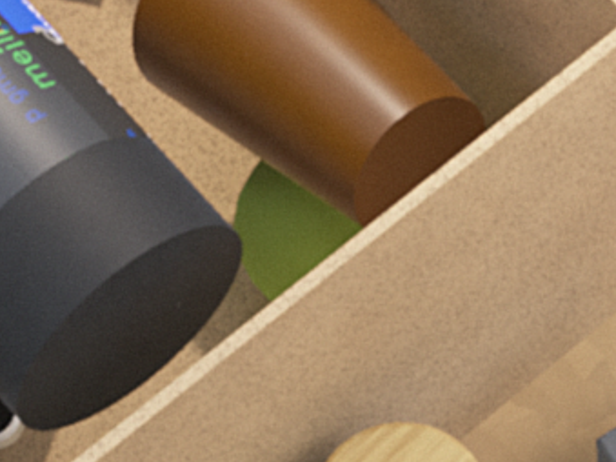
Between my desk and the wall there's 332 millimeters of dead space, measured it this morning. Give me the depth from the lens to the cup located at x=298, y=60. approx. 1308 millimeters
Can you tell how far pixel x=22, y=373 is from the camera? approx. 1183 millimeters
